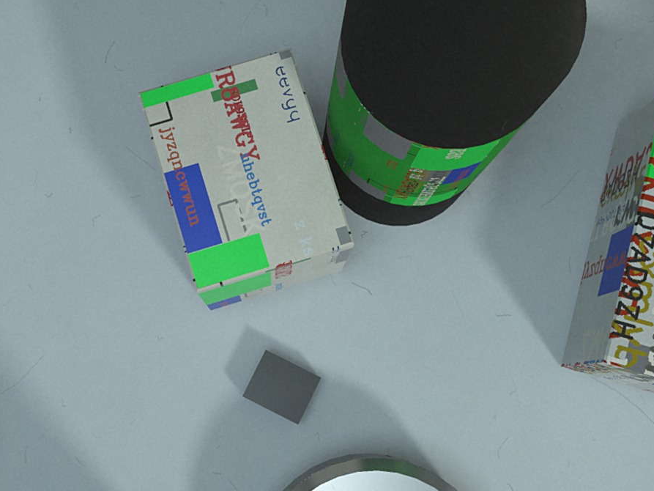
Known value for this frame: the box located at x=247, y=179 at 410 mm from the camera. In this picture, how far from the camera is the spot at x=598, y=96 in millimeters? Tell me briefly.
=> 518 mm.
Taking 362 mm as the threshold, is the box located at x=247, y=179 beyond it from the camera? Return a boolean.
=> true
